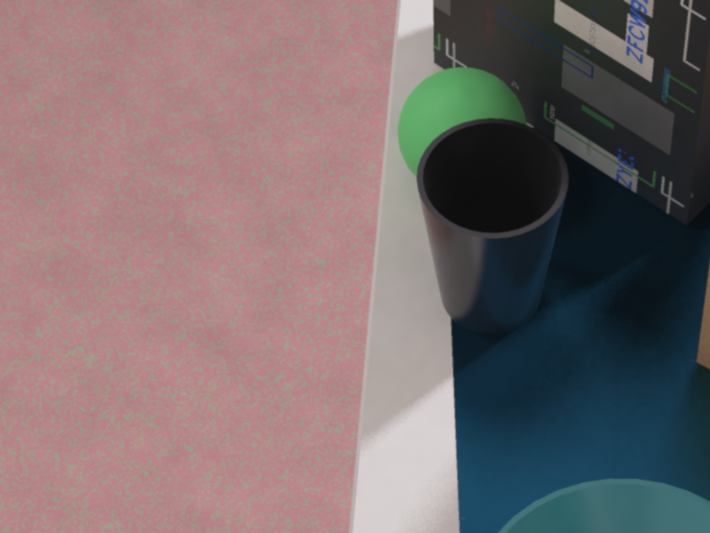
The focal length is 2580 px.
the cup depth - 4.2 ft
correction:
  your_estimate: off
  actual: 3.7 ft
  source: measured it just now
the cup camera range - 3.7 ft
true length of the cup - 0.3 ft
